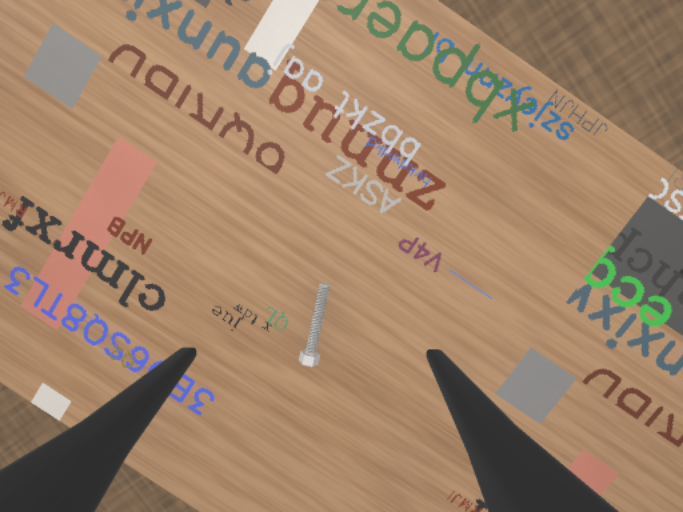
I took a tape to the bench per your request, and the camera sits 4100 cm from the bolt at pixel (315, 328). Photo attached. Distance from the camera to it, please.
I think there's been a mix-up: it looks like 19.7 cm, not 4100 cm.
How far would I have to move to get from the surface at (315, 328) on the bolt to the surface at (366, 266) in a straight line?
They're about 3.5 cm apart.
